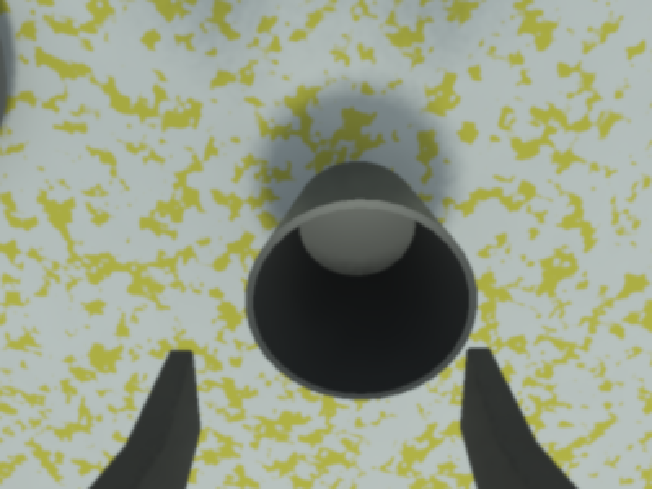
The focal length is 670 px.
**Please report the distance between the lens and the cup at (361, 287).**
roughly 321mm

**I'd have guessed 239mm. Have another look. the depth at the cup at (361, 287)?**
roughly 321mm

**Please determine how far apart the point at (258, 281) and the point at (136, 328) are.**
roughly 125mm

